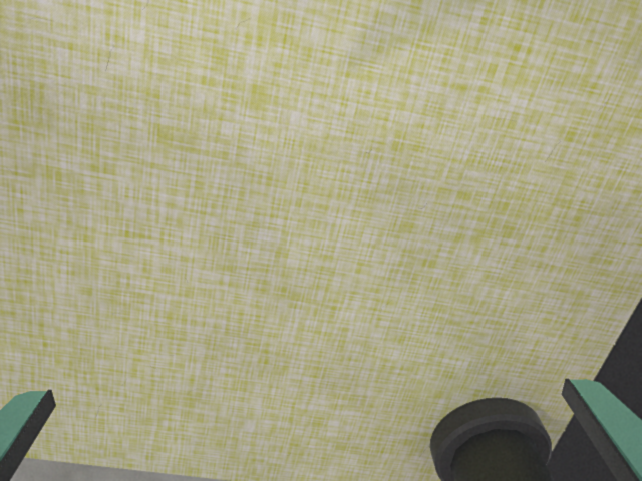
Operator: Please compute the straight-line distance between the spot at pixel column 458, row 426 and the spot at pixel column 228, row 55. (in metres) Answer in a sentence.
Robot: It comes to 0.3 meters.
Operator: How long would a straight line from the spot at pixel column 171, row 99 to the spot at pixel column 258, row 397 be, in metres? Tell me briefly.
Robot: Straight line: 0.221 meters.
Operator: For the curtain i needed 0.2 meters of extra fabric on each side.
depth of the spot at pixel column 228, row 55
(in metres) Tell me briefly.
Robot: Somewhere near 0.272 meters.
